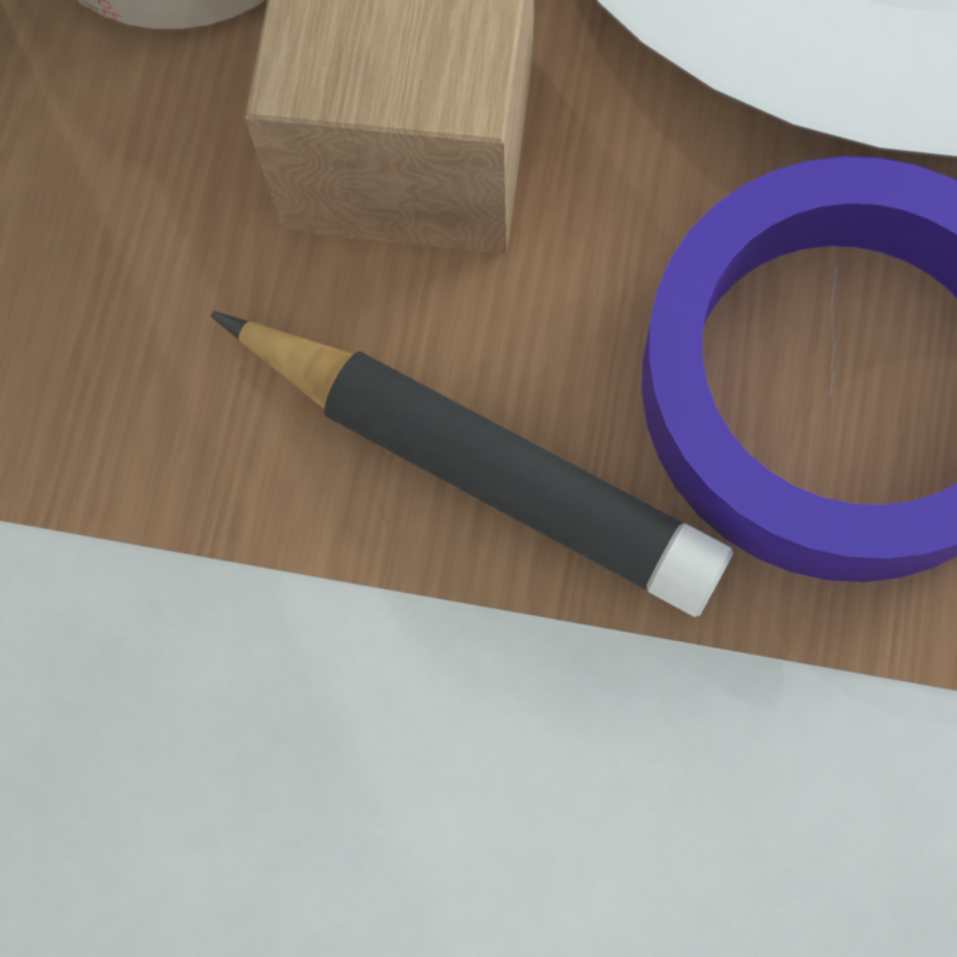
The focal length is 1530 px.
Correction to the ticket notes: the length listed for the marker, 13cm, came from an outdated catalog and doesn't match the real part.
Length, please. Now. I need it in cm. About 14.1cm.
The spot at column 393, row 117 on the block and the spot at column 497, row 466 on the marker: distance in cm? About 8.3cm.
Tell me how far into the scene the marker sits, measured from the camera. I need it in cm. About 35.9cm.
